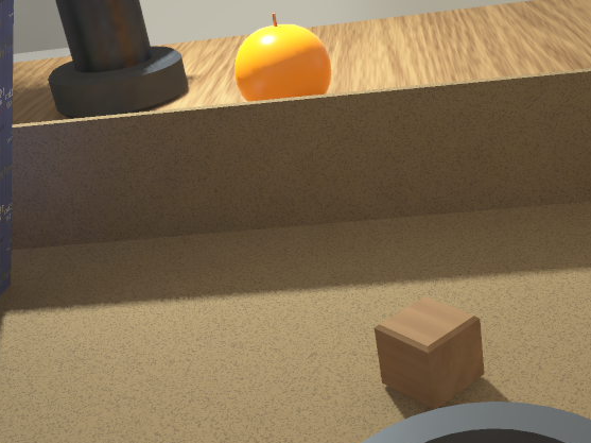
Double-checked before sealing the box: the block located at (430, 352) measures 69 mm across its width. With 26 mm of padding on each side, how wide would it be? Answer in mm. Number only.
121
